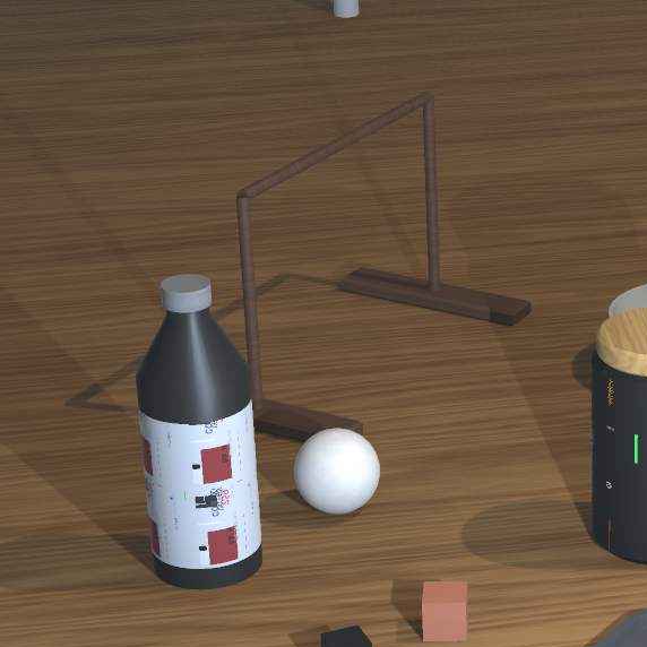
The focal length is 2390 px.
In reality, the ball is 0.06 meters wide.
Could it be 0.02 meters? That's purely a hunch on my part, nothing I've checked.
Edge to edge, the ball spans 0.06 meters.
